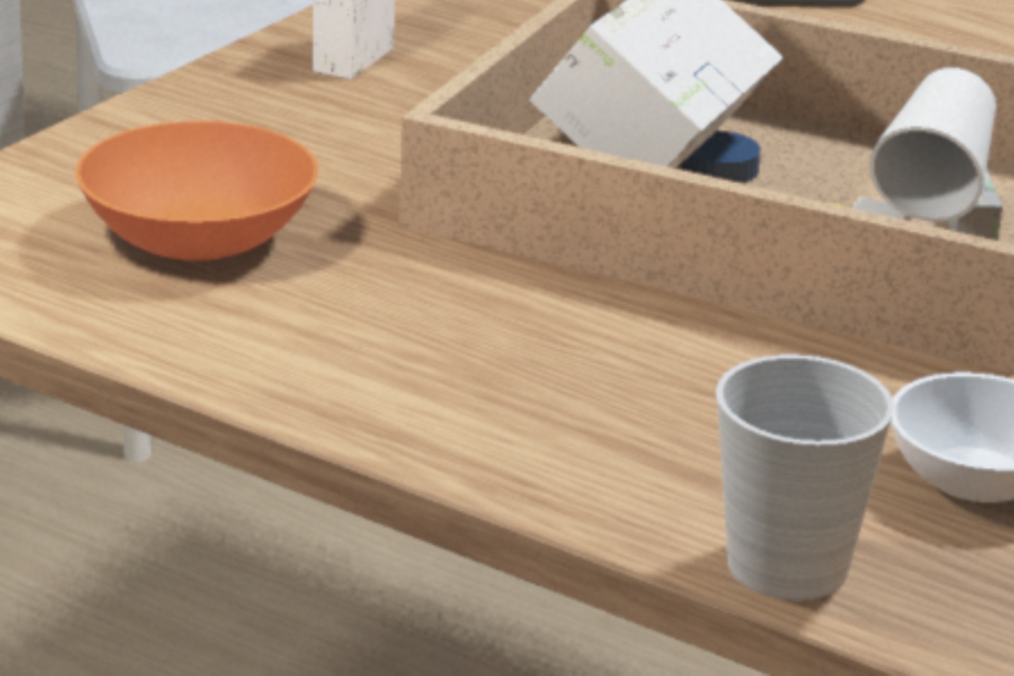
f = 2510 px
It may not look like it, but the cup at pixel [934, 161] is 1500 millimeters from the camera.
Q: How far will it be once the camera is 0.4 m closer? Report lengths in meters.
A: That comes to 1.1 m.
